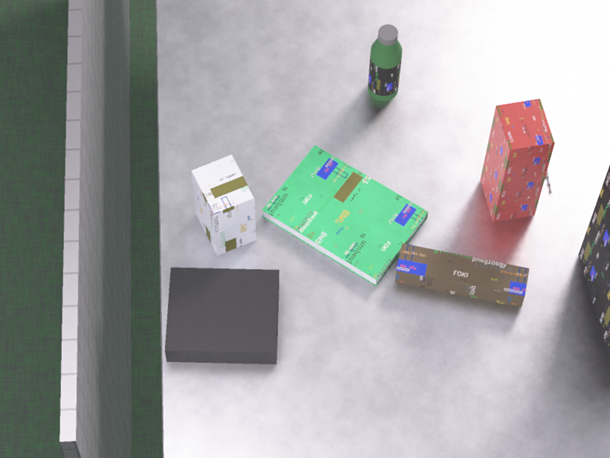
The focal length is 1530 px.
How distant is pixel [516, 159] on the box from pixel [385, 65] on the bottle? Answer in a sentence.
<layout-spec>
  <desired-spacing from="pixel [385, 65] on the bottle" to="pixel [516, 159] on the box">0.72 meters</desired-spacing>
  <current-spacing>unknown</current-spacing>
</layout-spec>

It comes to 0.29 meters.

